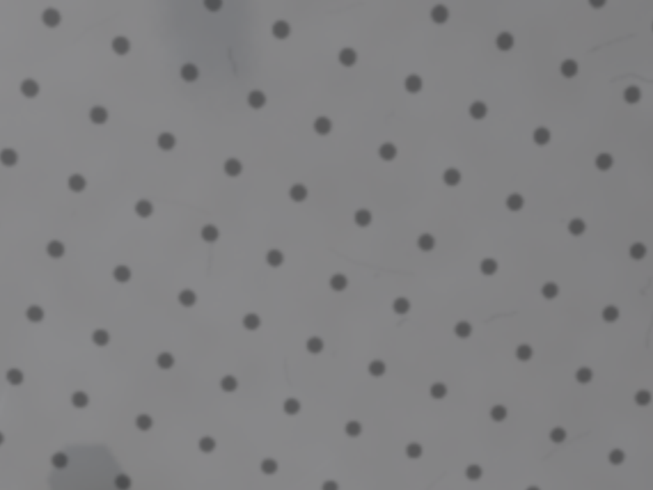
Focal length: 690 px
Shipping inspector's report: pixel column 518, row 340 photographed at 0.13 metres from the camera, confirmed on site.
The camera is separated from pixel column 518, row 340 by 0.13 metres.
